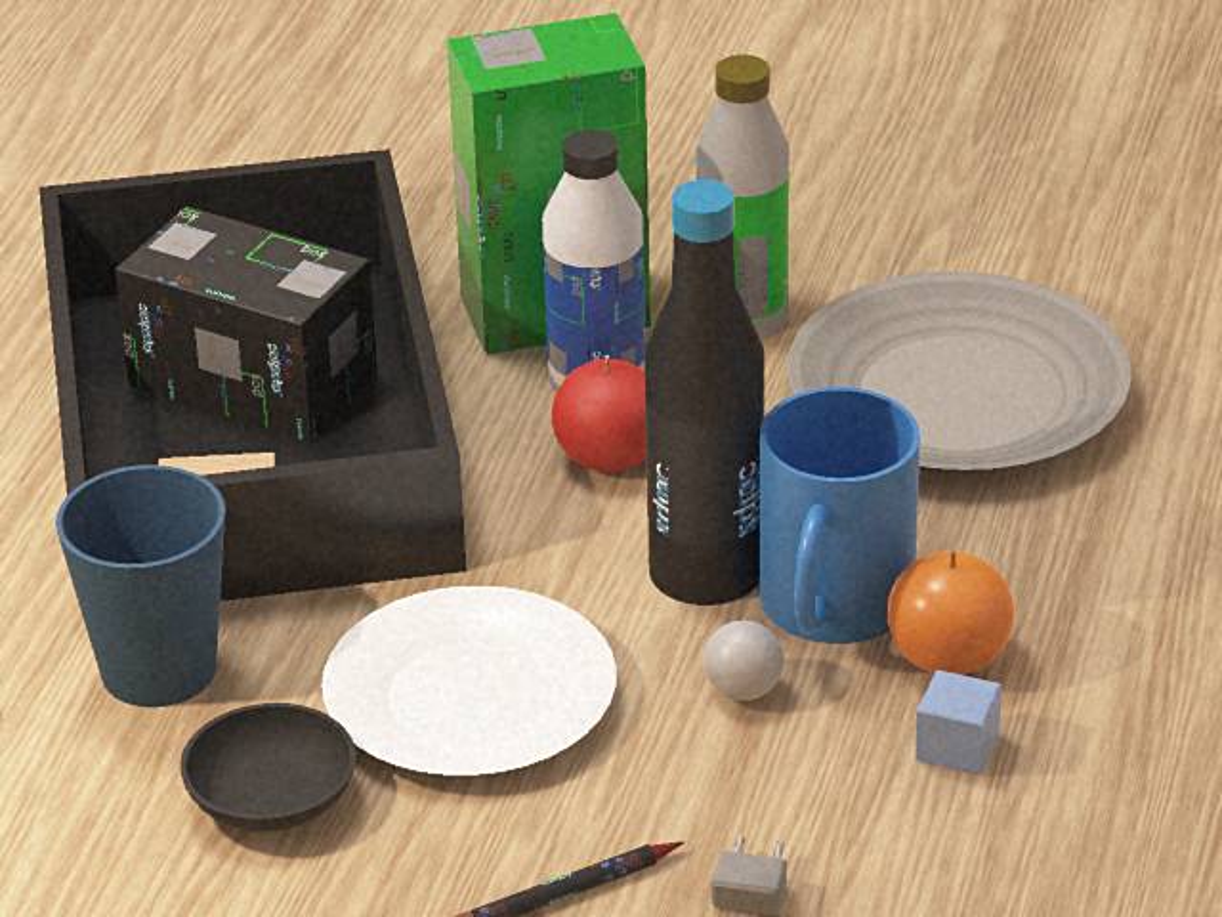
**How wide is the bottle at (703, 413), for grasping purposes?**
0.06 m

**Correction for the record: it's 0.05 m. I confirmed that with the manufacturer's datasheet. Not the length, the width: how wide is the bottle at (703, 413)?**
0.05 m

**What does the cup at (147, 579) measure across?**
0.06 m

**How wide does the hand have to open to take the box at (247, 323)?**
0.09 m

